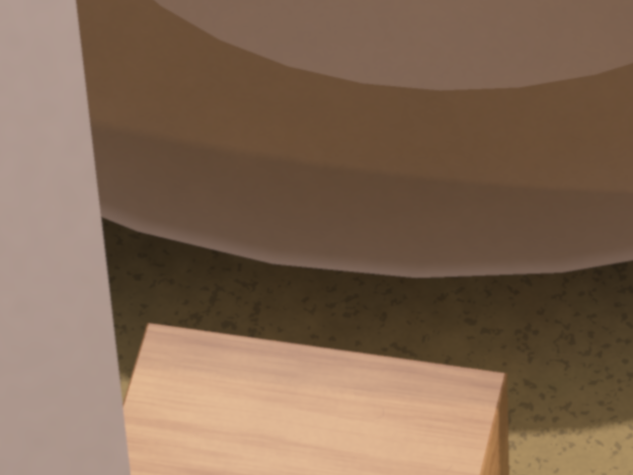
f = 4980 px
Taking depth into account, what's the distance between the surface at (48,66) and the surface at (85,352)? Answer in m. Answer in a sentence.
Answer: Going straight from the surface at (48,66) to the surface at (85,352) covers 0.049 meters.
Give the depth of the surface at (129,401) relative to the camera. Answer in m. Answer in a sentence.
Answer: In camera coordinates, the surface at (129,401) has a depth of 0.736 meters.
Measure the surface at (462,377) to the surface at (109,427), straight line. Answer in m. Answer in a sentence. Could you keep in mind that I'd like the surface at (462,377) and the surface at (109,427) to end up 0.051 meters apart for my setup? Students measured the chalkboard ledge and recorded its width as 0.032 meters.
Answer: The Euclidean distance from the surface at (462,377) to the surface at (109,427) measures 0.156 meters.
